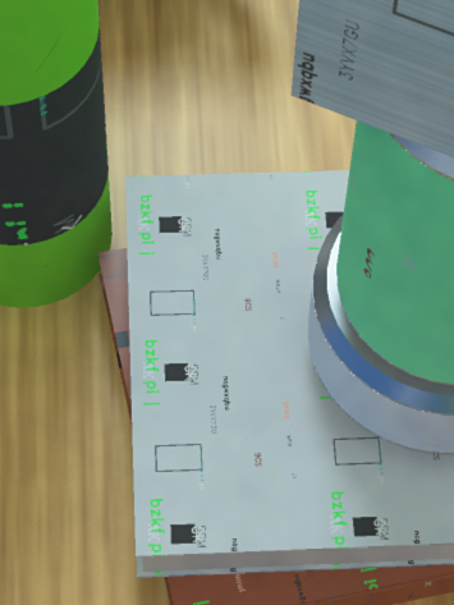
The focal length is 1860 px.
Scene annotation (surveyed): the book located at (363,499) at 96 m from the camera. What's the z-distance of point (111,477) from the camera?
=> 0.603 m.
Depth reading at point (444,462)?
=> 0.572 m.
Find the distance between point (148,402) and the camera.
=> 0.58 m.
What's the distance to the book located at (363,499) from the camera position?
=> I think there's been a mix-up: it looks like 0.565 m, not 96 m.
